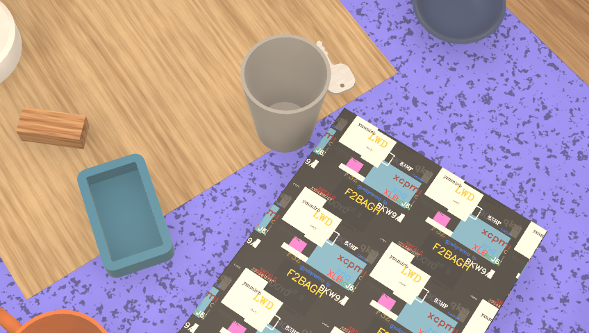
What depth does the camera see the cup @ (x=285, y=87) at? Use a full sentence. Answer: The distance from the camera to the cup @ (x=285, y=87) is 90.9 centimetres.
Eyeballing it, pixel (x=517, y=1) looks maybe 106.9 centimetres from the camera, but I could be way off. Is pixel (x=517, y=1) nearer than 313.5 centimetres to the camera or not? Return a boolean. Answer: True
